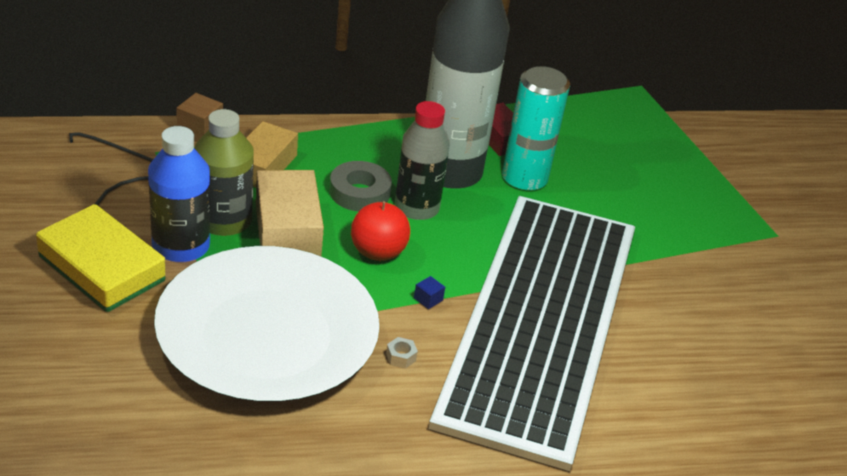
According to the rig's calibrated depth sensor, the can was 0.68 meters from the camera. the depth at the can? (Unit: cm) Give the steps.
Depth = 68.0 cm, as given
Answer: 68.0 cm
